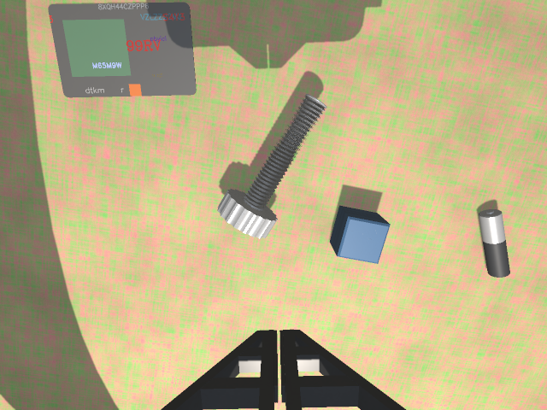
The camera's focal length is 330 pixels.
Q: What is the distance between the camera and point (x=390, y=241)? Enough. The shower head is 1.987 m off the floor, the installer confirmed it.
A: Depth: 0.249 m.
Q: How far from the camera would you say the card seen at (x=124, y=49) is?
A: It's roughly 0.208 m from the lens.
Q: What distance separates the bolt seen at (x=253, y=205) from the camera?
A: Around 0.211 m.
